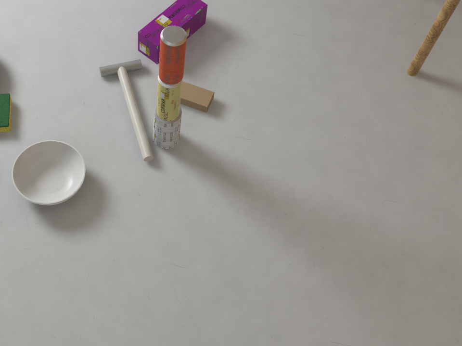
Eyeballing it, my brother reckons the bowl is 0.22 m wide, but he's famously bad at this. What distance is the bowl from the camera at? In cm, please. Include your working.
True size ≈ 17.1 cm
Edge pixels: (11, 172), (84, 172)
Size in pixels = 84 - 11 = 73 px
Focal length ≈ 660 px
Distance = focal length * true size / size in pixels = 660 * 17.1 / 73 = 154.6 cm
